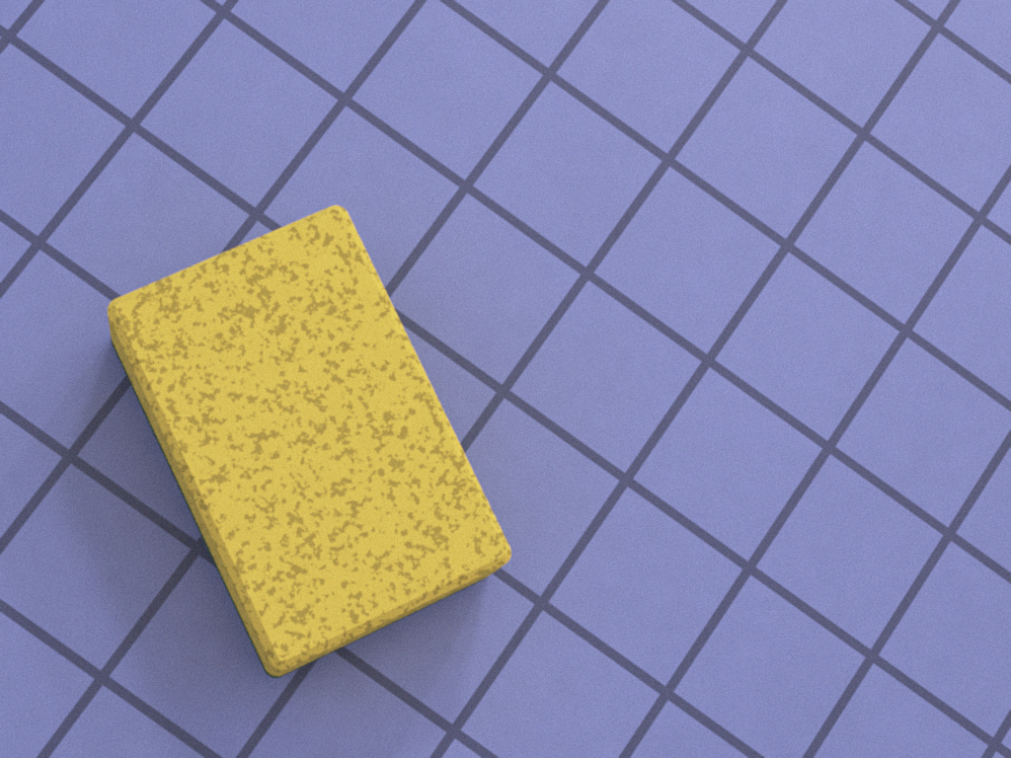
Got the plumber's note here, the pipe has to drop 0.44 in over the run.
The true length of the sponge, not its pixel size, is 4 in.
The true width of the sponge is 2.7 in.
